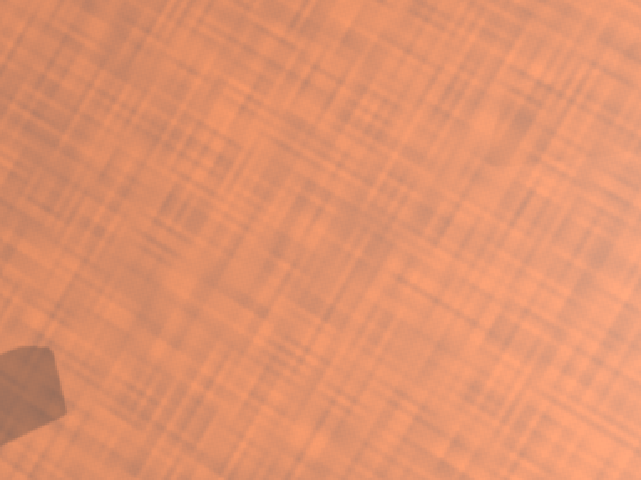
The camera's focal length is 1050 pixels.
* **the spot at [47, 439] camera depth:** 26.7 cm.
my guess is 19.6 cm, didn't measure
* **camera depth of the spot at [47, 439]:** 26.7 cm.
